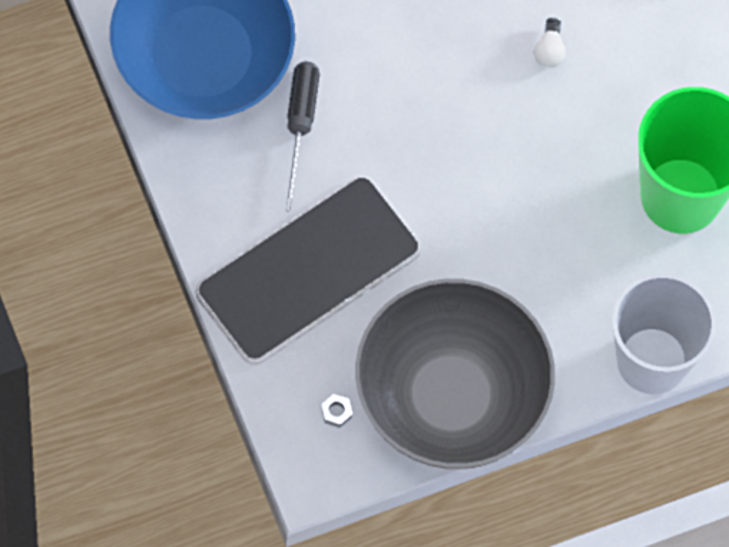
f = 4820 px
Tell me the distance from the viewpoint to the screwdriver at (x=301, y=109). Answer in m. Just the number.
3.5
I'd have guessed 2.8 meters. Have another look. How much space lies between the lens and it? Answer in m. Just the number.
3.5
